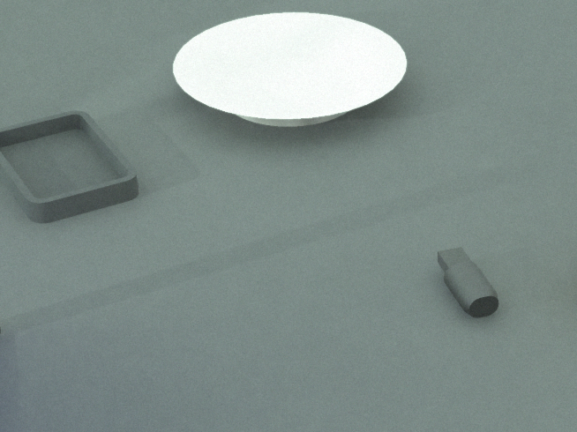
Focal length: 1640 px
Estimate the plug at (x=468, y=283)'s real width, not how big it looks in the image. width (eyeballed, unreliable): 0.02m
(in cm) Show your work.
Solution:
Depth: about 82.0 cm
Edge pixels: (451, 292), (481, 271)
Size in the image = sqrt((481 - 451)^2 + (292 - 271)^2) = 37 px
True size = depth * size in the image / focal length = 82.0 * 37 / 1640 = 1.9 cm
